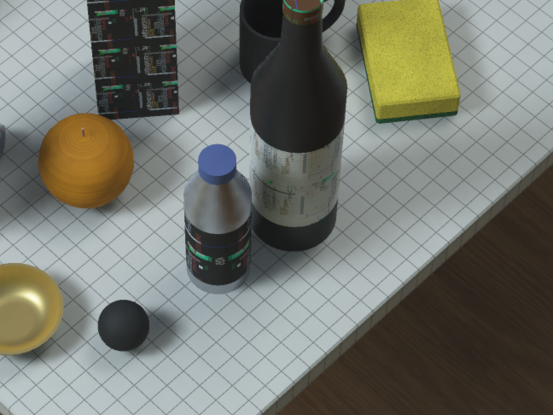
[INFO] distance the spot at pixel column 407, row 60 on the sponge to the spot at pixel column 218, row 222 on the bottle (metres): 0.3
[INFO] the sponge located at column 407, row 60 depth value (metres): 1.7
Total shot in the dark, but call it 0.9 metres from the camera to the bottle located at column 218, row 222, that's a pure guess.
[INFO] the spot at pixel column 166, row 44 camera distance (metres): 1.7
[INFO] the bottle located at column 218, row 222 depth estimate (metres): 1.5
